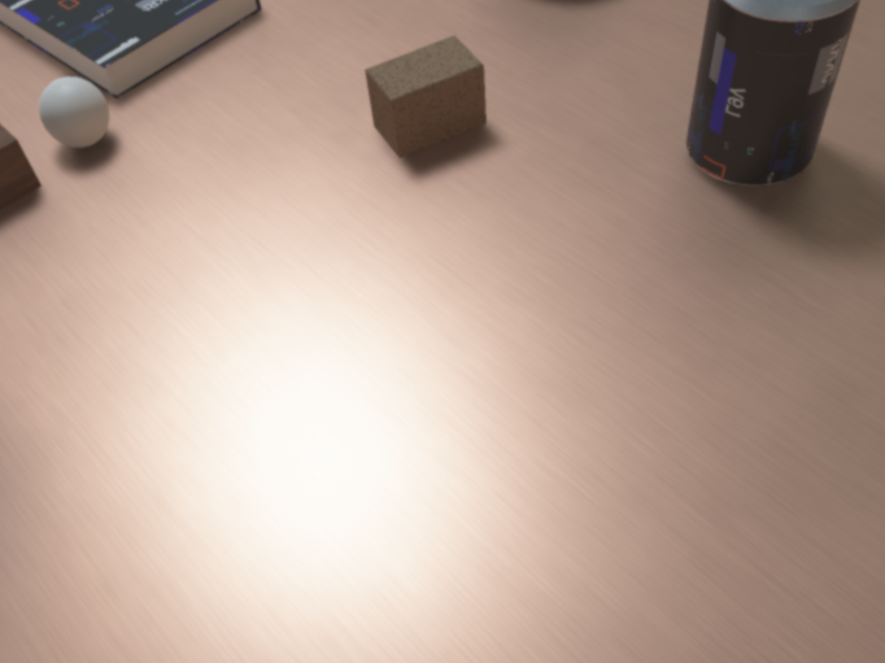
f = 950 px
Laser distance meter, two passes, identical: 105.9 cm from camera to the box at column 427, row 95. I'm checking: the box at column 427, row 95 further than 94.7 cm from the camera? Yes.
